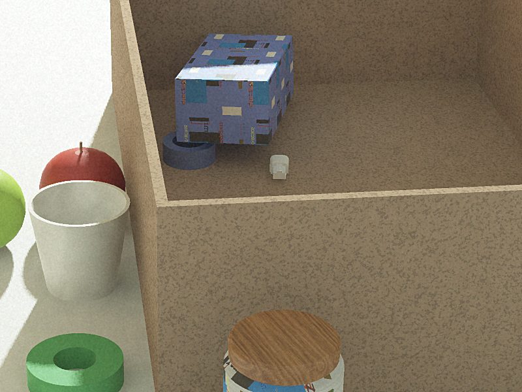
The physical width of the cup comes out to 6.9 centimeters.
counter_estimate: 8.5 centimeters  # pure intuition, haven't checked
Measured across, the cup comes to 6.9 centimeters.
